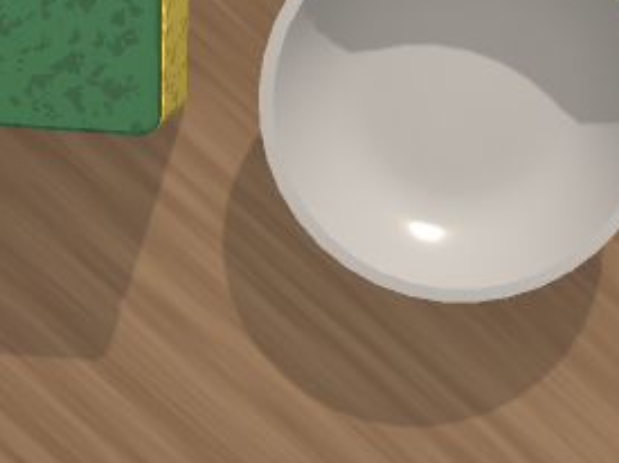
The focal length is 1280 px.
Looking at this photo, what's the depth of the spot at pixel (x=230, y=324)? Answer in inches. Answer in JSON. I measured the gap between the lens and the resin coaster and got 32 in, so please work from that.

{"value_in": 12}

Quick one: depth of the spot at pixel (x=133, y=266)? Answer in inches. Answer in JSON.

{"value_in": 12}

